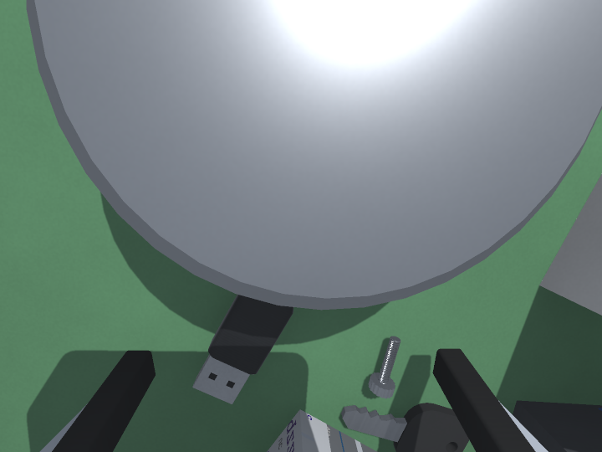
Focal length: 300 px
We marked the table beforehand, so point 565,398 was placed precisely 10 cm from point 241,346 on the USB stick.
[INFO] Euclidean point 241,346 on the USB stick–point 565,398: 10 cm.
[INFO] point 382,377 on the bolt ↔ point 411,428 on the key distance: 2 cm.
